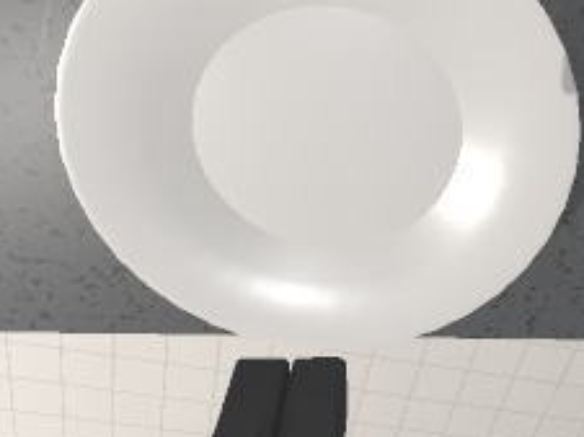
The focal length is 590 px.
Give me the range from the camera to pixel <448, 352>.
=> 25.8cm
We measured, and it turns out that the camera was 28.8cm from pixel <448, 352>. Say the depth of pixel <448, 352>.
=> 28.8cm
